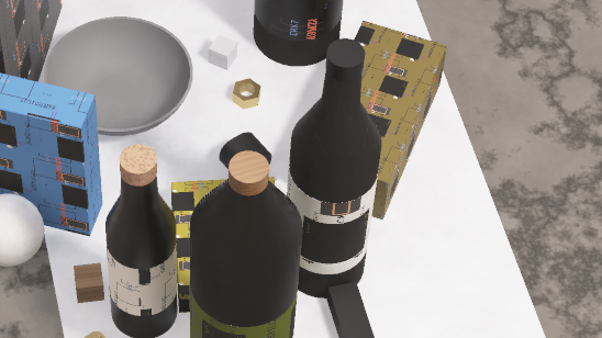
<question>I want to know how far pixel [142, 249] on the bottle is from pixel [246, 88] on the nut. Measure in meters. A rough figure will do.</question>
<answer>about 0.3 m</answer>
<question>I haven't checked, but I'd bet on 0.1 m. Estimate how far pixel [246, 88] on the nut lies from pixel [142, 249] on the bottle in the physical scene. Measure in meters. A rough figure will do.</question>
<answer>about 0.3 m</answer>
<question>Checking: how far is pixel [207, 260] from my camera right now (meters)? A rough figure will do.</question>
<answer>about 1.4 m</answer>
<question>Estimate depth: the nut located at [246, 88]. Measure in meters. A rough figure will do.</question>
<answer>about 1.7 m</answer>
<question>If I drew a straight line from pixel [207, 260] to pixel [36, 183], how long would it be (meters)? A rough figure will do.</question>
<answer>about 0.3 m</answer>
